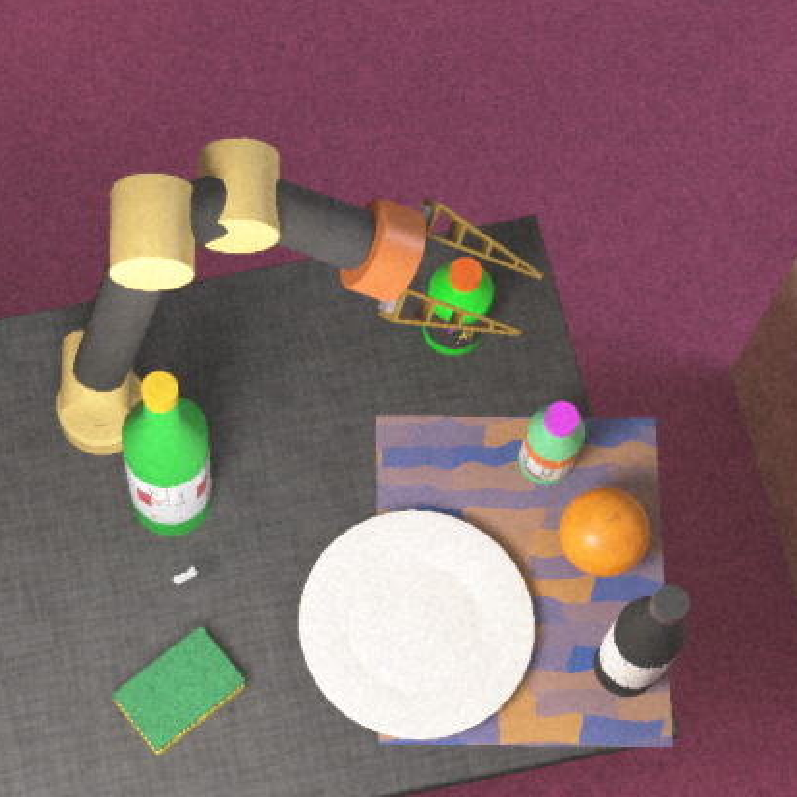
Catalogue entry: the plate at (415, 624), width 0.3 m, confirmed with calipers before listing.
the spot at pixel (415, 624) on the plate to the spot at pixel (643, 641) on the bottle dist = 0.3 m
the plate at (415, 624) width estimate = 0.3 m
